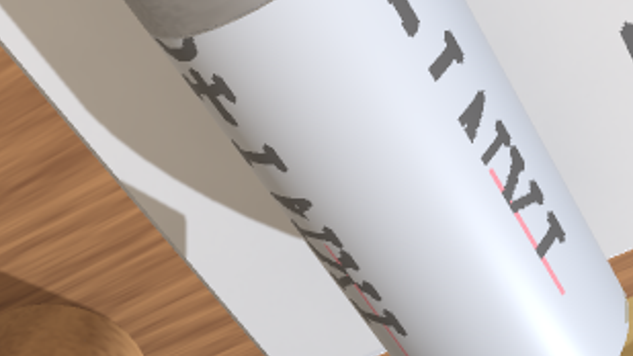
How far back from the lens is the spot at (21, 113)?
Approximately 18.1 cm.
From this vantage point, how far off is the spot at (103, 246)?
Approximately 19.9 cm.
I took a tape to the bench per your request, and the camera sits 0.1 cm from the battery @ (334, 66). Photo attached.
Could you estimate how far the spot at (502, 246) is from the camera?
Approximately 6.4 cm.
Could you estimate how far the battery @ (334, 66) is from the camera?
0.1 cm can't be right. It looks like about 5.5 cm.
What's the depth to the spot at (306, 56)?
Approximately 5.5 cm.
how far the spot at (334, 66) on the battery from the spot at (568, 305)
Approximately 2.6 cm.
